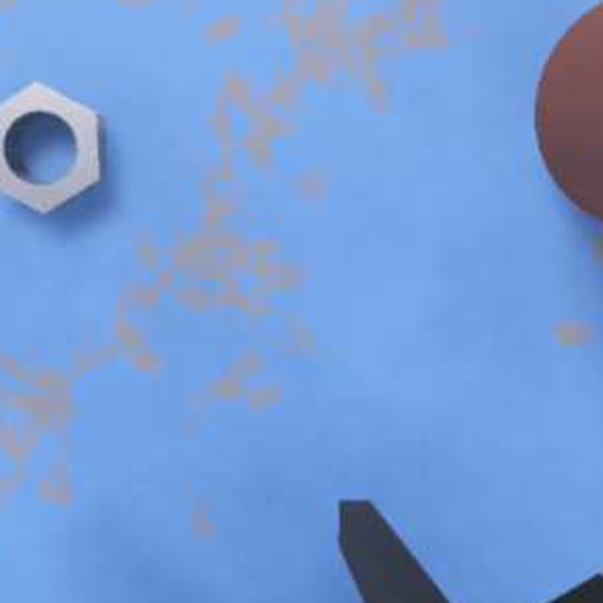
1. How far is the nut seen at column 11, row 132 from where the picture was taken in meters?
0.16 metres
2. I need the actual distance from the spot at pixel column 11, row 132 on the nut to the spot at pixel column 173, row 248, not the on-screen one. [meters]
0.059 metres
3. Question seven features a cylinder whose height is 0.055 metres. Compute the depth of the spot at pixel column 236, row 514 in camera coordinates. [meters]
0.212 metres
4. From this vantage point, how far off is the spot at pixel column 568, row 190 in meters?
0.2 metres
